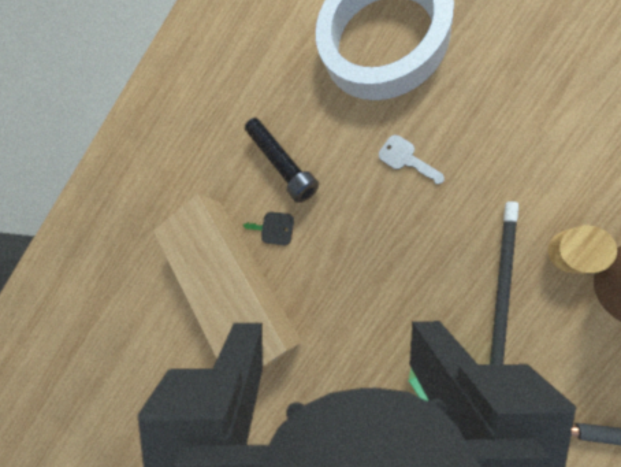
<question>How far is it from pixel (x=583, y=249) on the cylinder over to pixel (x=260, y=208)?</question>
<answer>~225 millimeters</answer>
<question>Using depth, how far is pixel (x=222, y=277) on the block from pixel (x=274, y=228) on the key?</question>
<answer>~58 millimeters</answer>
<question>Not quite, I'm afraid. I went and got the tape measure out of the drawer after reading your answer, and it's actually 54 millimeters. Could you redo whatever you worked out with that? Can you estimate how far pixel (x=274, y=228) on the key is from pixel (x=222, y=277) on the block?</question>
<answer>54 millimeters</answer>
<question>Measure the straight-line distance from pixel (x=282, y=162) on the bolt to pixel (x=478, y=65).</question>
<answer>~151 millimeters</answer>
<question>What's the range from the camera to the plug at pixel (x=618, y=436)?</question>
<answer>~173 millimeters</answer>
